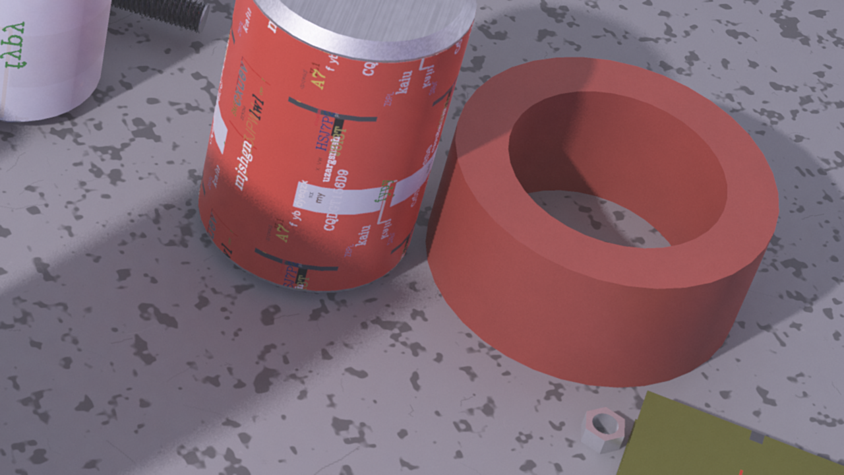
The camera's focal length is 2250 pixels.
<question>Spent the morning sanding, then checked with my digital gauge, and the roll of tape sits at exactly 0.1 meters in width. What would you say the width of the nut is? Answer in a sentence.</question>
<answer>Measured across, the nut comes to 0.013 meters.</answer>
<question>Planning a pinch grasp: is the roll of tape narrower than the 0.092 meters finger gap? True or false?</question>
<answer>False</answer>
